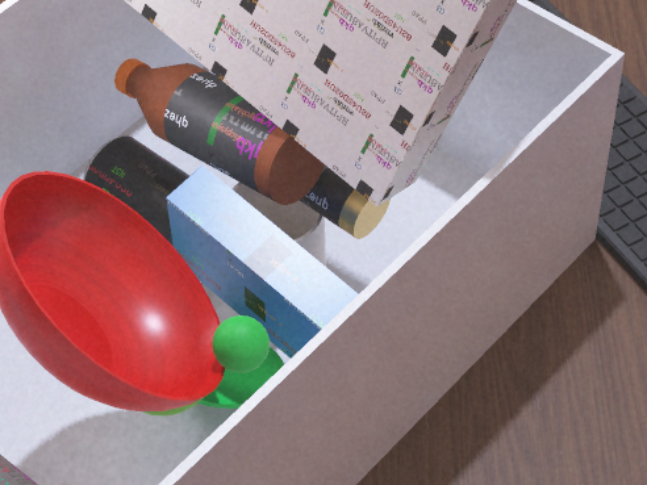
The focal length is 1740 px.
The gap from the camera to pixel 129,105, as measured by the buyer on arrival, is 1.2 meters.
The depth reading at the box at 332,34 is 1 meter.
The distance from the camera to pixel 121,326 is 1 meter.
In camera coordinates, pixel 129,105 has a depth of 1.2 meters.
